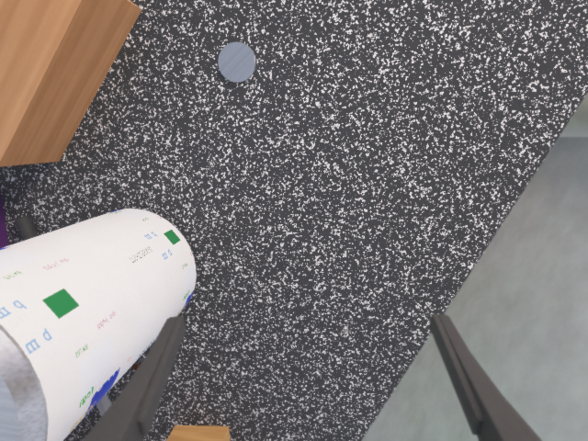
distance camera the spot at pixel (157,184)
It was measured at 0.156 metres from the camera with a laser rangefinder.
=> It's 0.156 metres away.
